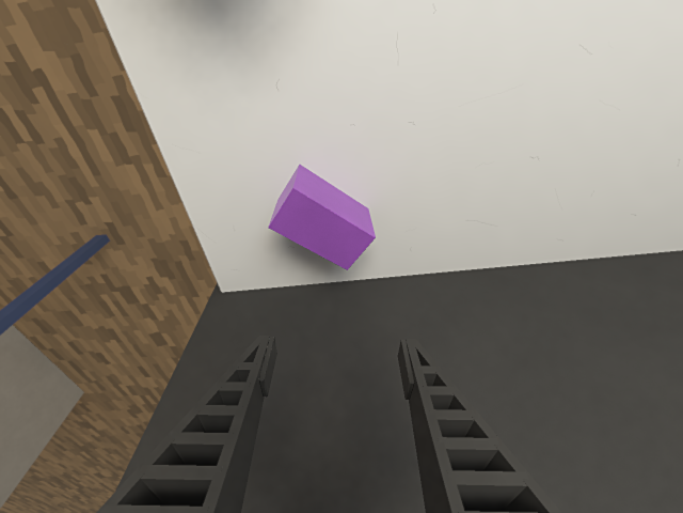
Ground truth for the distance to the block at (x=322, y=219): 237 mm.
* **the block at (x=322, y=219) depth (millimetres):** 237
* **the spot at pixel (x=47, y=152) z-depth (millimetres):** 1152
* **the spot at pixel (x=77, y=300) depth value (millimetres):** 1590
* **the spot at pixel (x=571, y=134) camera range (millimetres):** 261
